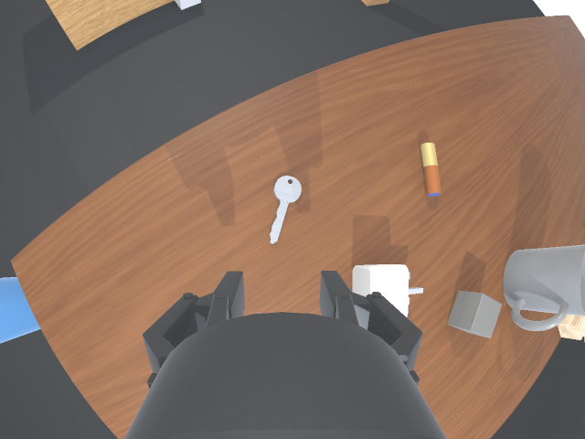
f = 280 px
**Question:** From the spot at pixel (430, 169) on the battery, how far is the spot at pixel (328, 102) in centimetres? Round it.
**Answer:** My estimate is 11 centimetres.

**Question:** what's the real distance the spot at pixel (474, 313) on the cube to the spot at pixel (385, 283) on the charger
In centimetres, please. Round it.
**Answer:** roughly 11 centimetres

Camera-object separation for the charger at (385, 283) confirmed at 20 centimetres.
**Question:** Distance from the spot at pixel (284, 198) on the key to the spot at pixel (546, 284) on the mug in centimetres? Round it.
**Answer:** It comes to 29 centimetres.

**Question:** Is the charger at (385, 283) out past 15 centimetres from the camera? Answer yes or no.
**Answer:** yes

